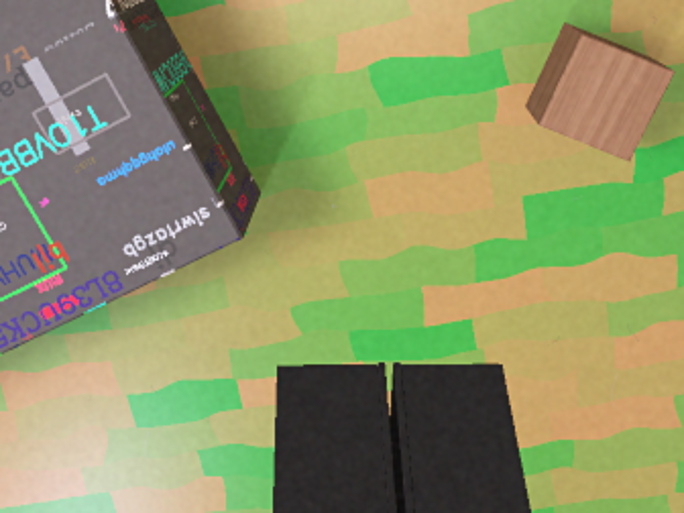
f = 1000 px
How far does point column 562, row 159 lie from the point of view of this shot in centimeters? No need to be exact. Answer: 32 centimetres.
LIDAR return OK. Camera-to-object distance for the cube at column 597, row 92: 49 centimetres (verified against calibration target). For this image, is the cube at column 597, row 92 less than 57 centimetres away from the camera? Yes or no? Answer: Yes.
